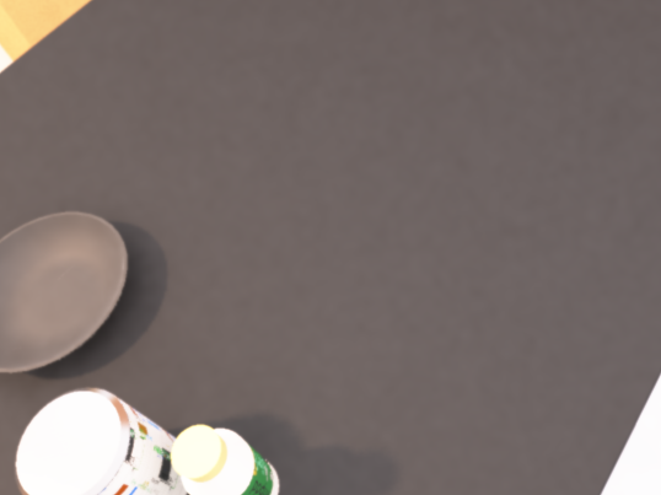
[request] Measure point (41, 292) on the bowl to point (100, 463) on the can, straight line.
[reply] about 10.5 in
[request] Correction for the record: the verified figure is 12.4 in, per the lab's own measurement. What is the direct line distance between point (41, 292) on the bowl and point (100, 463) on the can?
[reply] 12.4 in
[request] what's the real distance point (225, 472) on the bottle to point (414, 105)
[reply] about 19.2 in
